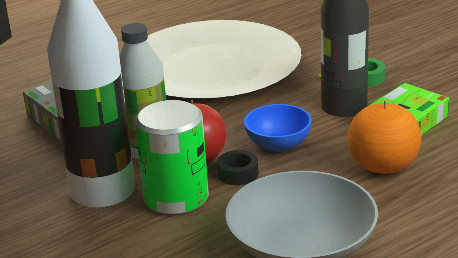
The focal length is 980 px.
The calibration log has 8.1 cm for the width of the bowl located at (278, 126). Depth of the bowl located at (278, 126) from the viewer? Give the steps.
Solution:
Real size = 8.1 cm, as given
Edge pixels: (245, 127), (310, 127)
Apparent size = 310 − 245 = 65 px
Depth = focal length × real size / apparent size = 980 × 8.1 / 65 = 122.1 cm
